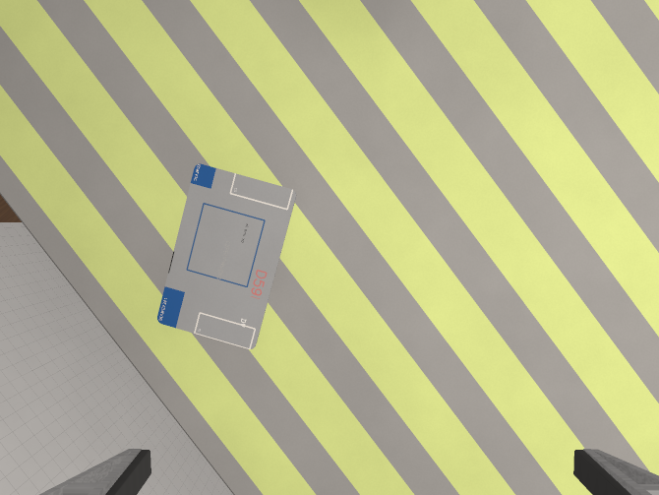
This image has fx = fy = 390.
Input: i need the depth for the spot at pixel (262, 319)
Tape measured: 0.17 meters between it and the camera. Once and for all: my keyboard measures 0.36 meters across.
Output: 0.17 meters
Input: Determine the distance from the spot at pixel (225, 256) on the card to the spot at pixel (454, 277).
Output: 0.1 meters
